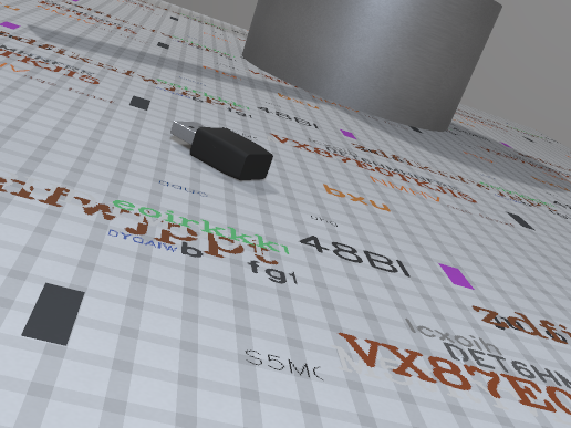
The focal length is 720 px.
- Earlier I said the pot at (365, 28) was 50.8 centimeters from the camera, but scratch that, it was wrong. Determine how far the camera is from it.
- 45.1 centimeters
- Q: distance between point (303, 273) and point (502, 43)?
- 355.6 centimeters
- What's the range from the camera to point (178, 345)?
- 12.6 centimeters
